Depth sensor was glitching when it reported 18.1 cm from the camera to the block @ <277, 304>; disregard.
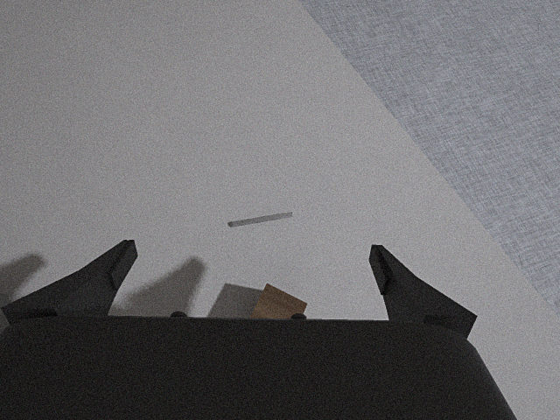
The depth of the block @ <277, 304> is 21.1 cm.
